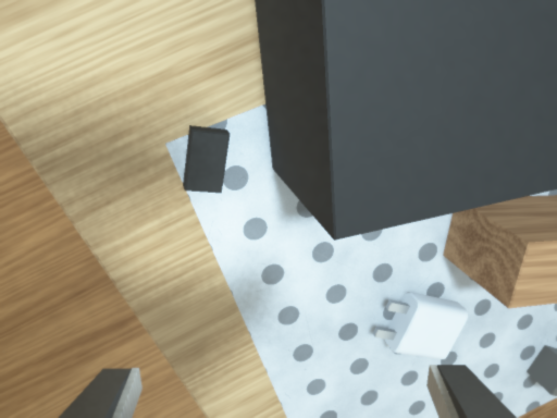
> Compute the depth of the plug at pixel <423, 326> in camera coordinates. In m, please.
0.341 metres
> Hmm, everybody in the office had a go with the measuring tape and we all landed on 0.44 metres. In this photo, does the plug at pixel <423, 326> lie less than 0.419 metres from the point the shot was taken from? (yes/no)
No
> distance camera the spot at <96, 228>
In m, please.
0.348 metres
